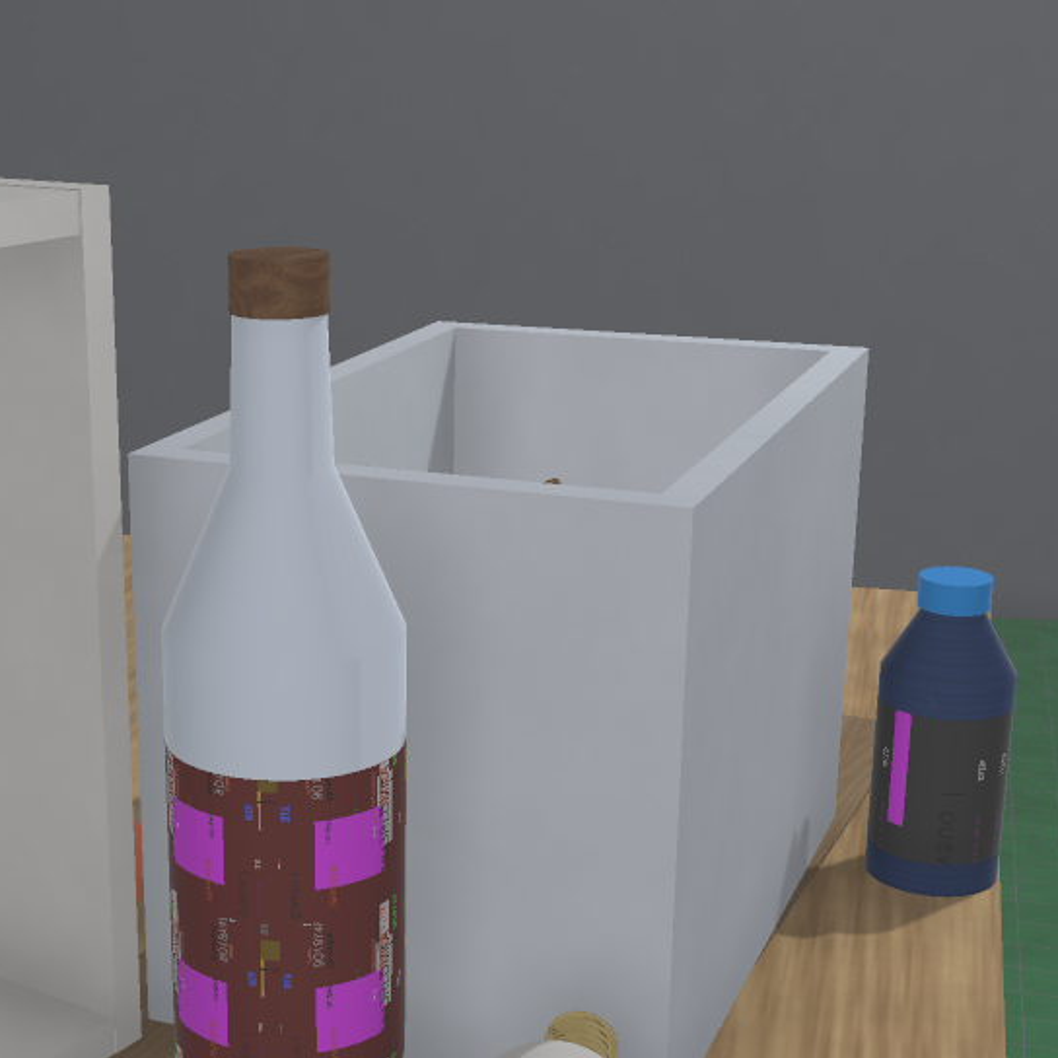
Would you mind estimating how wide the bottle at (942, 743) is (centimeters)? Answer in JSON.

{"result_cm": 5.5}

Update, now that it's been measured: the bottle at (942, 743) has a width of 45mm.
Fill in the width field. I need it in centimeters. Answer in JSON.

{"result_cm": 4.5}

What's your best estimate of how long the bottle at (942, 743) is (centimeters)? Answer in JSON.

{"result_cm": 11.6}

